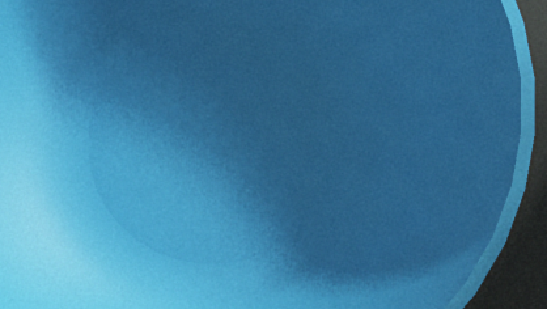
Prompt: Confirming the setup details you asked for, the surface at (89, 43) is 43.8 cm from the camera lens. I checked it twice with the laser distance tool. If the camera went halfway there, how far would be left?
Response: 21.9 cm

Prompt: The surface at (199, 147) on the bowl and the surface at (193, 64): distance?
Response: Around 2.7 cm

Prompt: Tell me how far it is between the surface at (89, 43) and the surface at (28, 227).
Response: Around 6.4 cm

